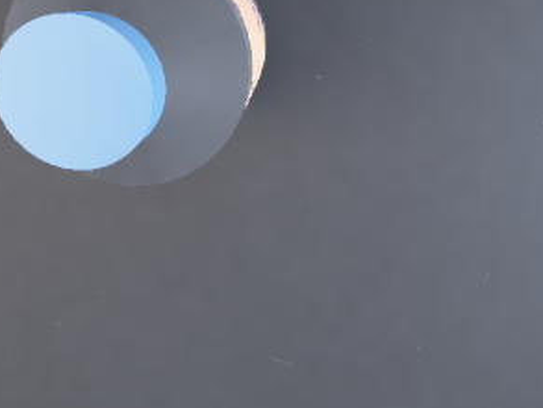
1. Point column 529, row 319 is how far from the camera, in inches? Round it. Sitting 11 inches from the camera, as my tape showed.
11
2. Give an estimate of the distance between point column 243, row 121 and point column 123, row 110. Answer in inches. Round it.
5
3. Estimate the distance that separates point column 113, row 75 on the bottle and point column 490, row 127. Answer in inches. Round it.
7
